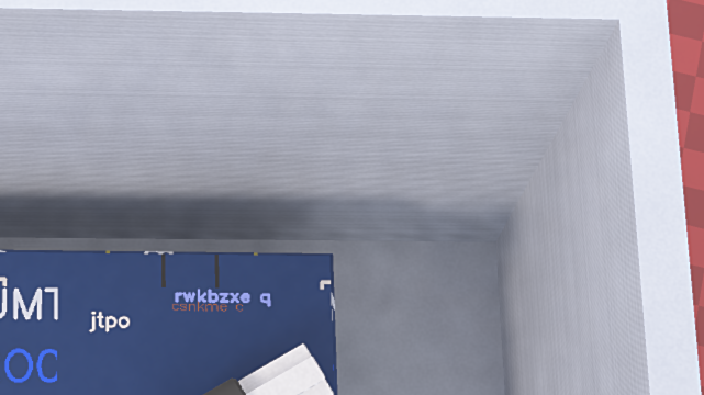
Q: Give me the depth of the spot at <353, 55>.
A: approximately 17.2 in
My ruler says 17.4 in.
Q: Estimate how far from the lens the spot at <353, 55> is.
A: 17.4 in
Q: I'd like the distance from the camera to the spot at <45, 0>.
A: approximately 16.5 in
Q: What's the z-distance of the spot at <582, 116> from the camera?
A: approximately 18.1 in
